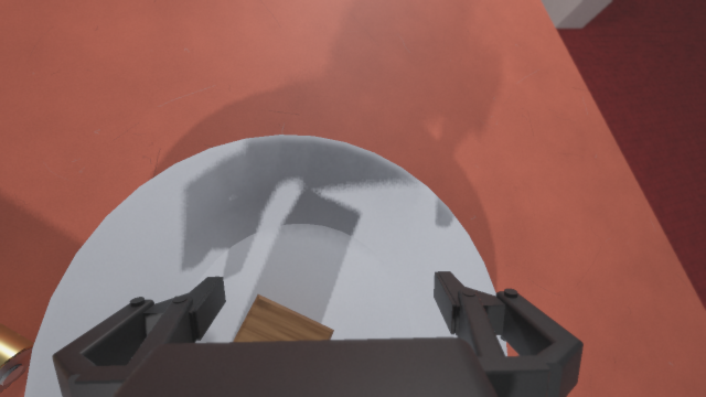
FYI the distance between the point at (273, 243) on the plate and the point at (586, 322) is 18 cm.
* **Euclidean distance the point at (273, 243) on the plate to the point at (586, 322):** 18 cm
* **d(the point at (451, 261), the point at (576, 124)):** 17 cm
